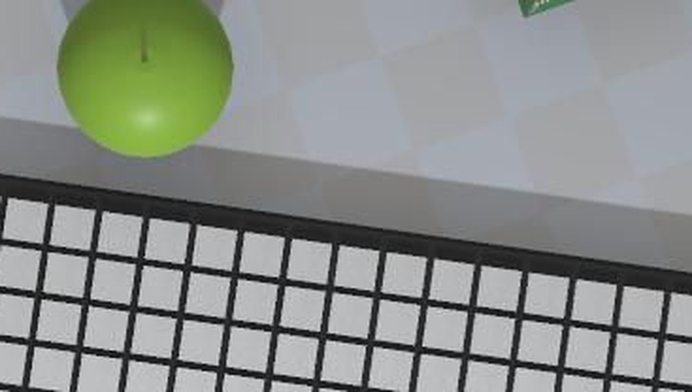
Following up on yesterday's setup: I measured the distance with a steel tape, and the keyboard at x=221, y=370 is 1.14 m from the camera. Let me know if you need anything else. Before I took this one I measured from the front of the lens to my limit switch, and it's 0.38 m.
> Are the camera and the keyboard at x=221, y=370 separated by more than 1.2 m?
No.
